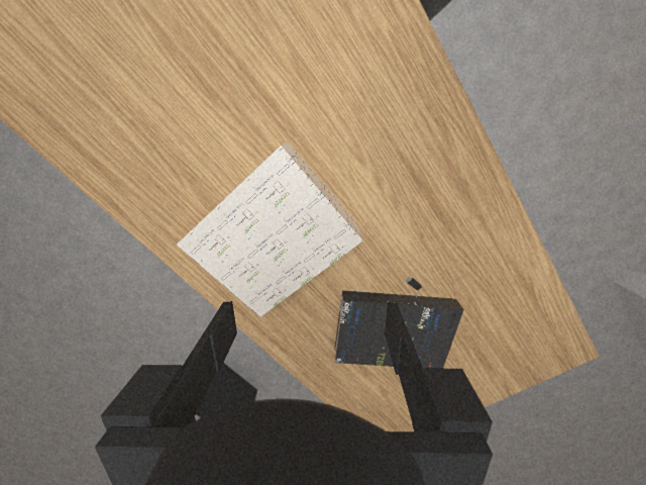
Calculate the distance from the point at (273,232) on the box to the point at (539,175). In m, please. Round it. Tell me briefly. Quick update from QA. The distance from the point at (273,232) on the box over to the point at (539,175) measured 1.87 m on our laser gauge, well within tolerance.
1.87 m, as you mentioned.

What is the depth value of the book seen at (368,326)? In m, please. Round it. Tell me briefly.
The depth is 0.59 m.

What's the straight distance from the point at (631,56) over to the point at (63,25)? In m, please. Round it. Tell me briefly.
It comes to 2.29 m.

